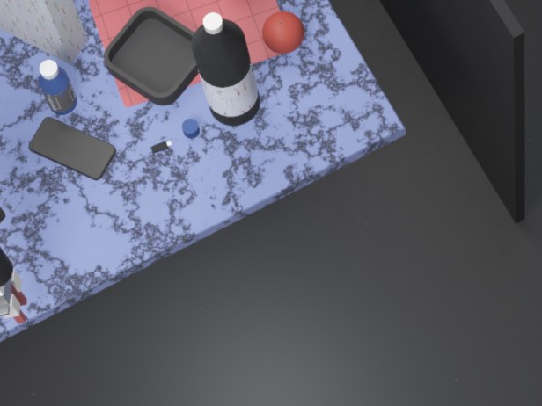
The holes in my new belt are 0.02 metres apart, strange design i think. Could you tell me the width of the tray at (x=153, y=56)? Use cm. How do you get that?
Depth ~ 406.0 cm
Opposite edges: (120, 31), (192, 80)
Apparent size = sqrt((192 - 120)**2 + (80 - 31)**2) = 87 px
Focal length ~ 2370 px
Real size = depth * apparent size / focal length = 406.0 * 87 / 2370 = 14.9 cm
